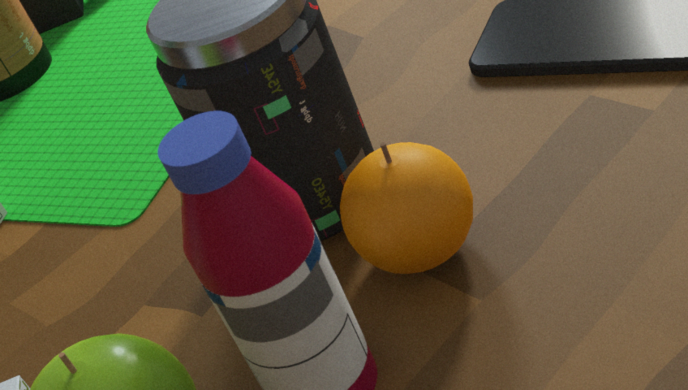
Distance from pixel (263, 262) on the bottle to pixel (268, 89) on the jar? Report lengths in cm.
11.1 centimetres
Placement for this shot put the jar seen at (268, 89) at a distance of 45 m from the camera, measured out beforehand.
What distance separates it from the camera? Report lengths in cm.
That 45 m doesn't fit this picture. I'd estimate 44.7 centimetres.
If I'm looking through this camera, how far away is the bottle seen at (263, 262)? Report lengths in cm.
36.2 centimetres
